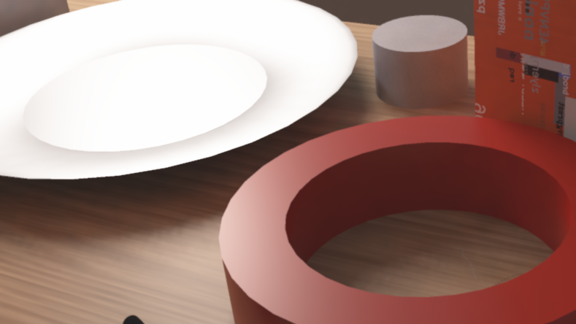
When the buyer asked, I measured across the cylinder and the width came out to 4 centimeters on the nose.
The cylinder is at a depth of 40 centimeters.
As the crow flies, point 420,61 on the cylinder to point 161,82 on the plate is 13 centimeters.
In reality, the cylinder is 4 centimeters wide.
